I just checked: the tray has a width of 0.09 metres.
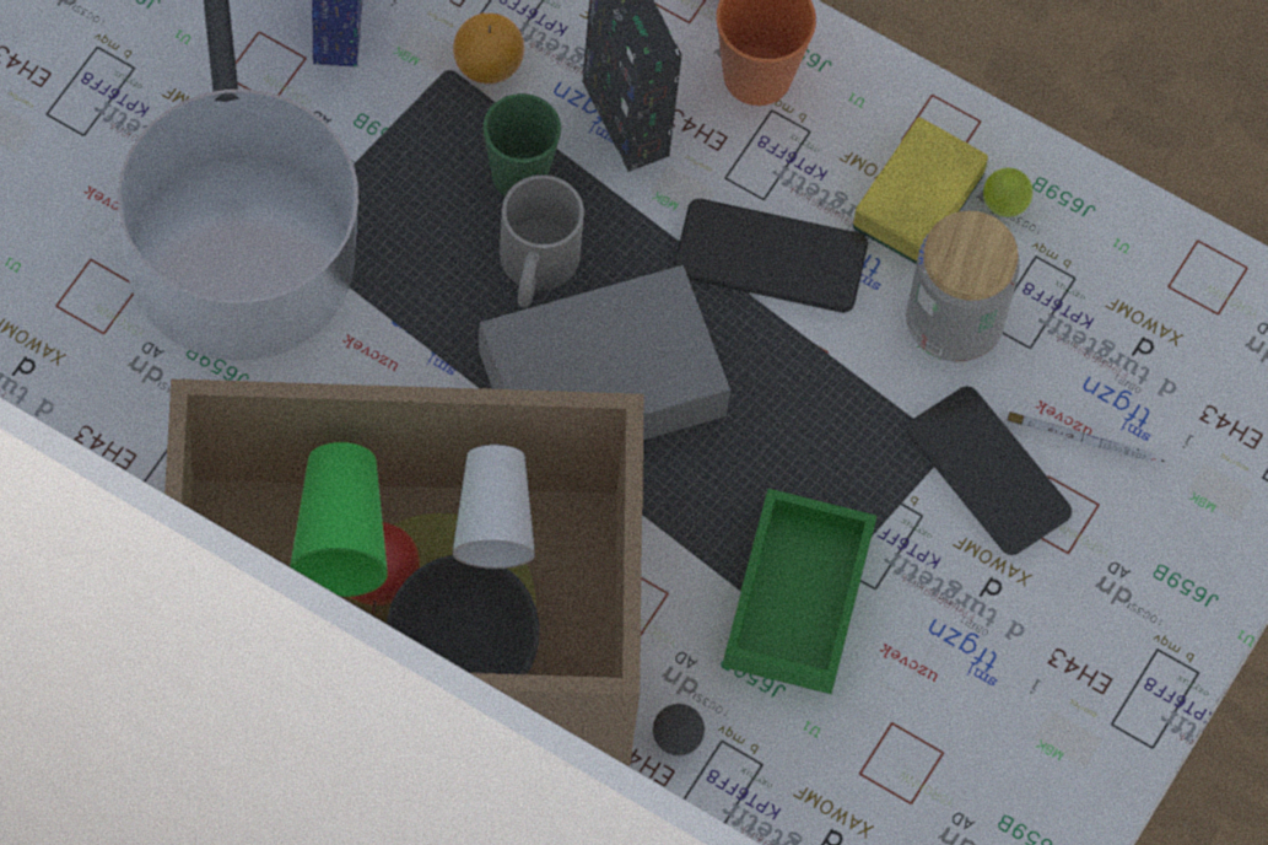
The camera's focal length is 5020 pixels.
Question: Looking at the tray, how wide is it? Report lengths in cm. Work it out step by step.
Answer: True size ≈ 9.0 cm (your figure)
No estimate is needed, so the answer is 9.0 cm.
